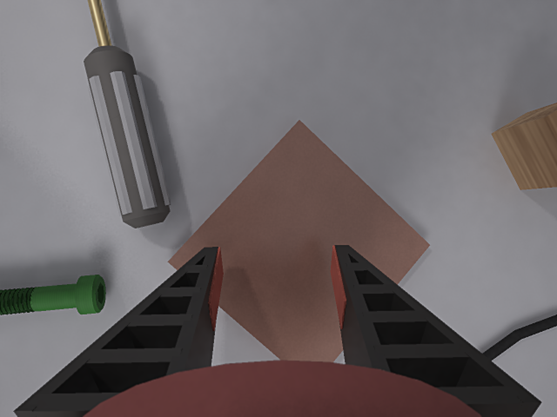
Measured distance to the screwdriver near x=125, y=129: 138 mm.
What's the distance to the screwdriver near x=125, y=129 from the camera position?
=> 138 mm
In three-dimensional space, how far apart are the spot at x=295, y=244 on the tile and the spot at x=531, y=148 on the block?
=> 110 mm
